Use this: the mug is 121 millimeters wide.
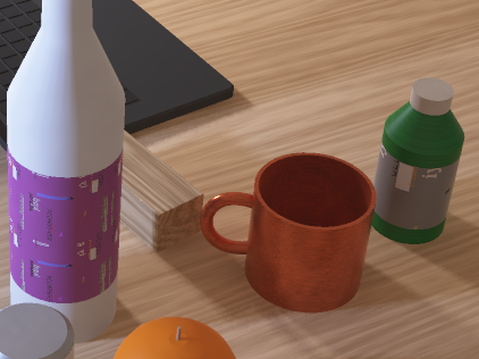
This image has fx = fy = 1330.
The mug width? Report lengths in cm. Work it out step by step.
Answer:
Physical size ≈ 12.1 cm (your figure)
There's nothing to calculate: the width is 12.1 cm.
